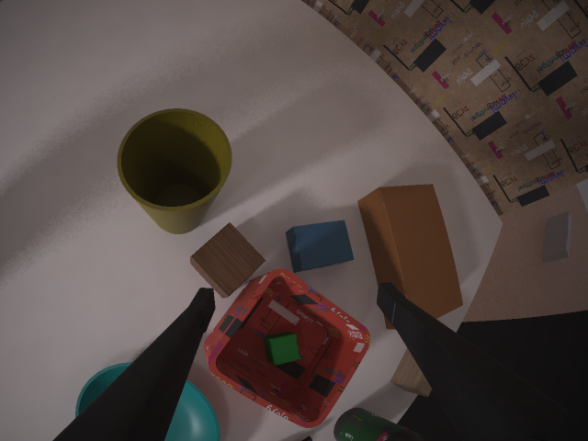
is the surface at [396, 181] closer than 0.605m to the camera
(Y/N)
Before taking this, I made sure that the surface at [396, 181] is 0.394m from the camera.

Y.

